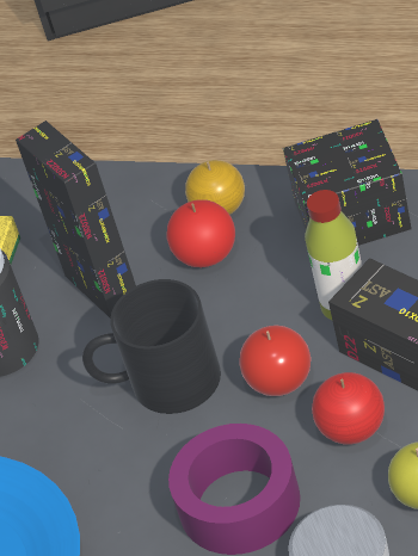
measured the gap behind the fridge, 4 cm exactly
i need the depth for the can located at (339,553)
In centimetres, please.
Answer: 171 cm.
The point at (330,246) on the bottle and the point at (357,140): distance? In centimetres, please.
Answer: 17 cm.
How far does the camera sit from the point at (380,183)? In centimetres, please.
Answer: 195 cm.
